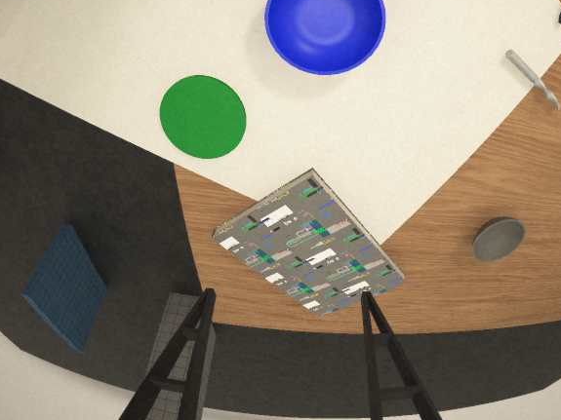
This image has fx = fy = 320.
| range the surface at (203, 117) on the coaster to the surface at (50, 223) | 164.4 centimetres |
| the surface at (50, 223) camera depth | 142.8 centimetres |
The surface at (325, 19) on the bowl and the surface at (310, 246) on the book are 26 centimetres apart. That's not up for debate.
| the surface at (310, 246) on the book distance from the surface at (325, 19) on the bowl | 26 centimetres |
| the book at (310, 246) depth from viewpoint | 39.2 centimetres |
